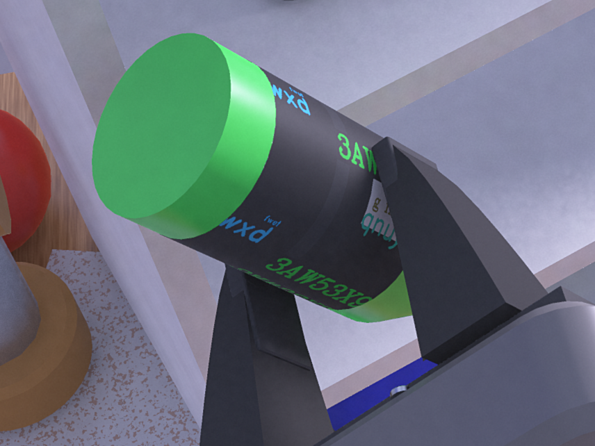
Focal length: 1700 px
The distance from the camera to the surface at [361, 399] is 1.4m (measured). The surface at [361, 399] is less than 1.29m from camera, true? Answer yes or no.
no
